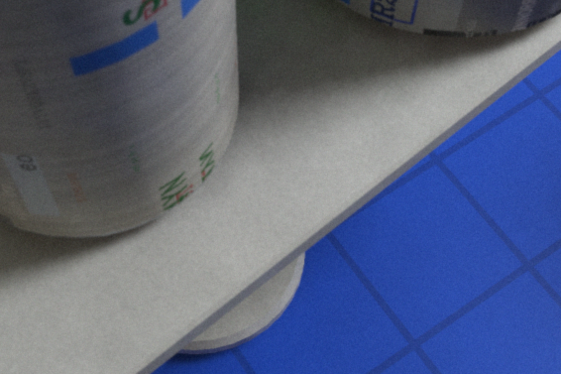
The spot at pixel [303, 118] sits 22 cm from the camera.
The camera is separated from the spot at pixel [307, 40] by 22 cm.
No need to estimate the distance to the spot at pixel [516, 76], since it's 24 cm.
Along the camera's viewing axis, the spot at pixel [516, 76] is 24 cm out.
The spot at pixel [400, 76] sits 24 cm from the camera.
